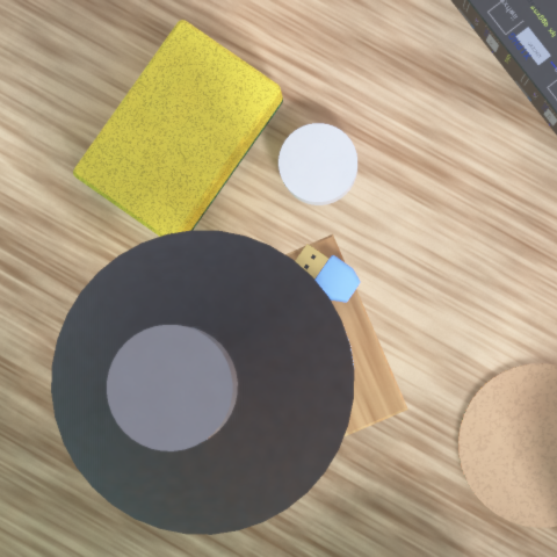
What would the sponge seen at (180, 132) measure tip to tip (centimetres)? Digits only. 10.3
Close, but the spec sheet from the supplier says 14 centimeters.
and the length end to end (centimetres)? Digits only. 14
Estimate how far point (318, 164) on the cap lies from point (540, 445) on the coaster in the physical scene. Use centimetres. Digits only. 26.7
